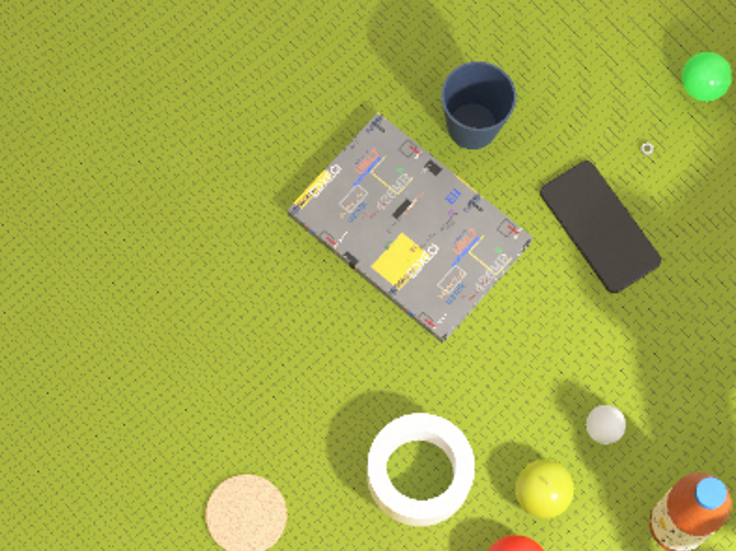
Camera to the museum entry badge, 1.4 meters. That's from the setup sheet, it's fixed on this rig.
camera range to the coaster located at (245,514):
2.13 meters
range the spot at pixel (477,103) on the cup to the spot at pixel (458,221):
0.15 meters
